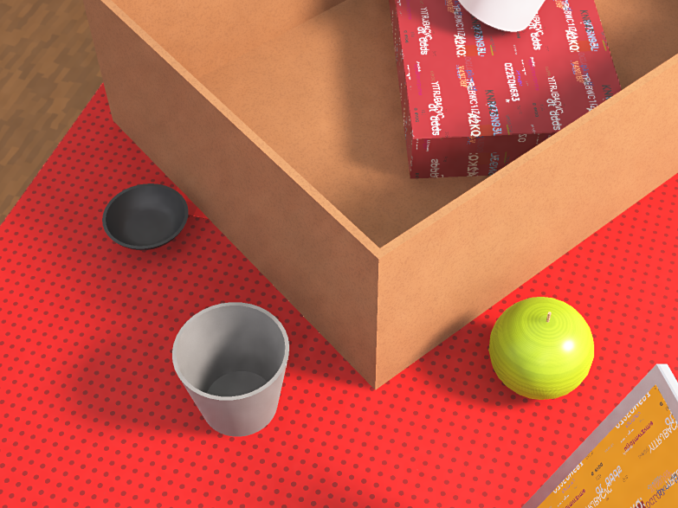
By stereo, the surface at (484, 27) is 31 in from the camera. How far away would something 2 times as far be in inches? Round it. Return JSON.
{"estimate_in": 62}
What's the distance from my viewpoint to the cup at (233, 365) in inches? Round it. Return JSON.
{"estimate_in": 25}
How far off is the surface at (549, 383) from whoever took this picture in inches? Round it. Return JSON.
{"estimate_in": 24}
